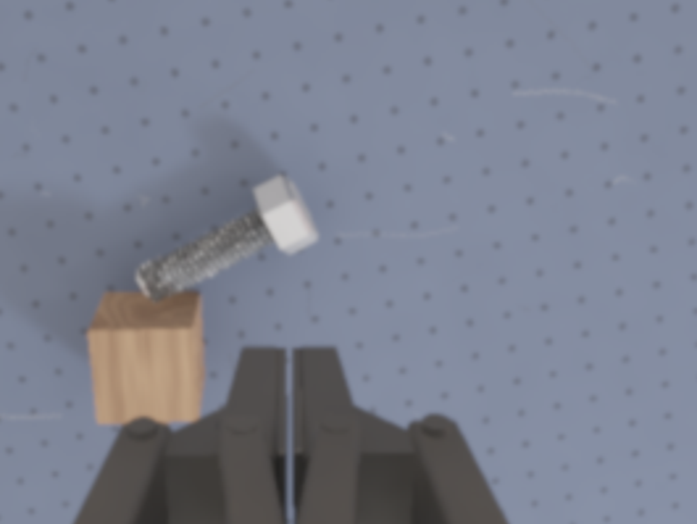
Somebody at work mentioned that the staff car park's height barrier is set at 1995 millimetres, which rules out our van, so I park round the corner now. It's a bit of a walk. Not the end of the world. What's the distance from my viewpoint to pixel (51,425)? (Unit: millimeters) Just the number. 302
